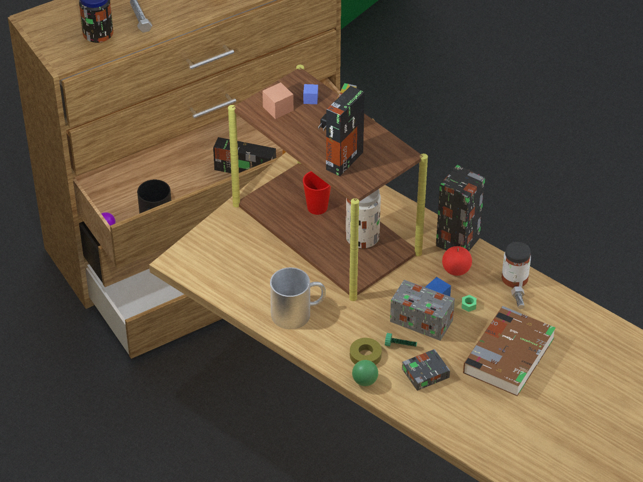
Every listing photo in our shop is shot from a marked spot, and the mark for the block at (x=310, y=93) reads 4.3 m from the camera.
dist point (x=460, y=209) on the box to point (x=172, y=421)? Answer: About 1.19 m.
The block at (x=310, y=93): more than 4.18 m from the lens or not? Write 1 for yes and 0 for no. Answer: 1
